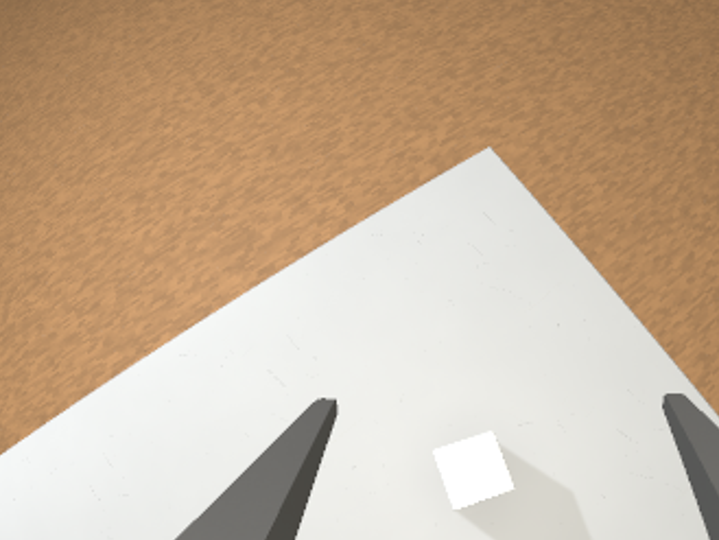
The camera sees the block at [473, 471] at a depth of 37.8 centimeters.
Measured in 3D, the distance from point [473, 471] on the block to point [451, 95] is 133.7 centimeters.
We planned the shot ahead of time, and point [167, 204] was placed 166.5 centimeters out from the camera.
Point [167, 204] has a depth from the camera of 166.5 centimeters.
